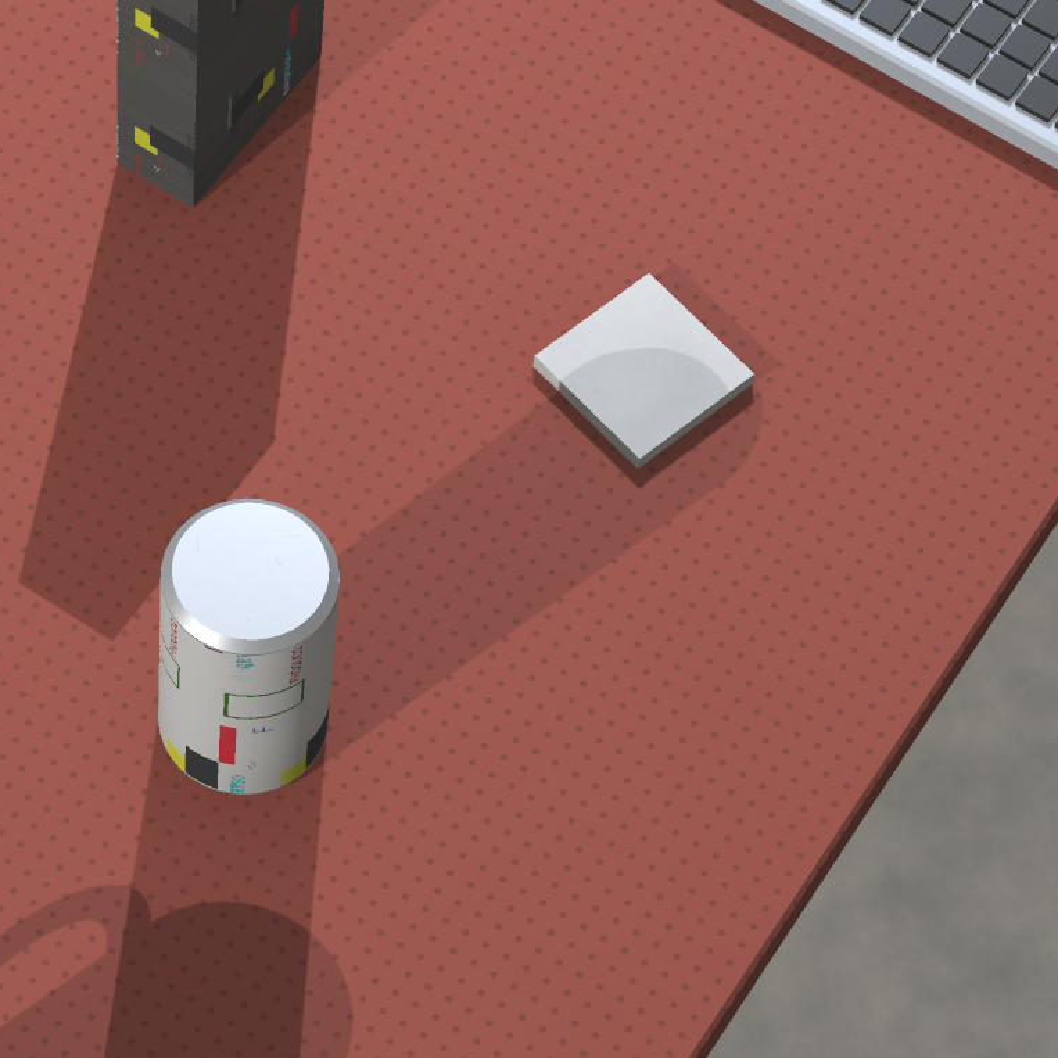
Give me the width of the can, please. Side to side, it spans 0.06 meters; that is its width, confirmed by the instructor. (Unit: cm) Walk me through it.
Real size ~ 6.0 cm (as stated)
So the width is 6.0 cm.
